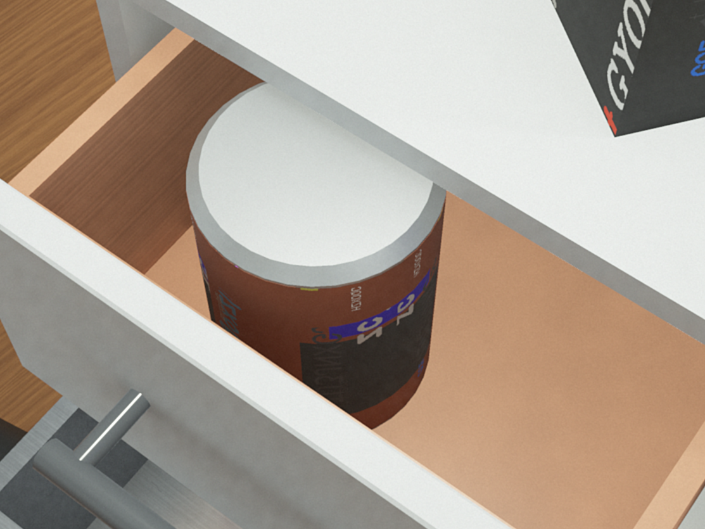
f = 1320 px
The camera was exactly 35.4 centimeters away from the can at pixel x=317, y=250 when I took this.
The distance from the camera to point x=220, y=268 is 36.7 centimeters.
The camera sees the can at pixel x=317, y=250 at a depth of 35.4 centimeters.
